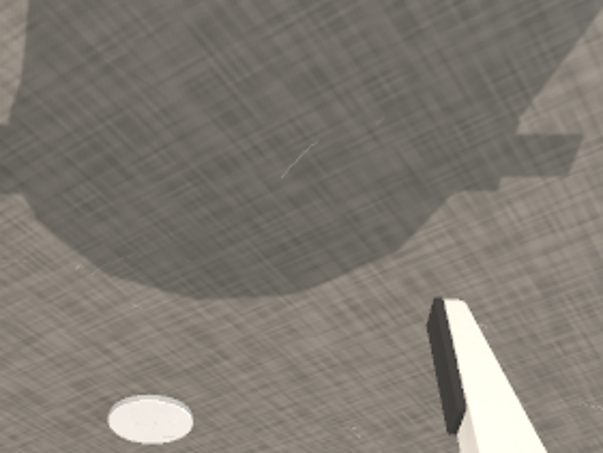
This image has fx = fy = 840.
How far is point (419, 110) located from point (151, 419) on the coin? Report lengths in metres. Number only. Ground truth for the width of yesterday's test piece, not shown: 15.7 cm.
0.114

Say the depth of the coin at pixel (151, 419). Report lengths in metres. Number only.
0.216

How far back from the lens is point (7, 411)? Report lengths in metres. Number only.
0.213

